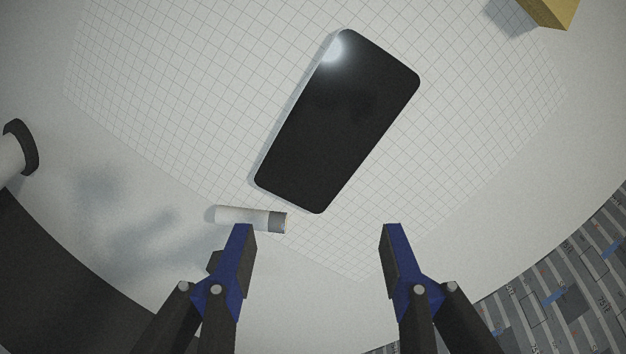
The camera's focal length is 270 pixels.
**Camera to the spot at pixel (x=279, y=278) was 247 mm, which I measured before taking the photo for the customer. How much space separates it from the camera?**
247 mm

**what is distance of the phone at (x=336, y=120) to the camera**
155 mm

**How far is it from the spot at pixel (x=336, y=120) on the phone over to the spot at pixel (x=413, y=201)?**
88 mm

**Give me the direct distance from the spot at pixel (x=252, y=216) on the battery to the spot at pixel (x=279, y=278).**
92 mm

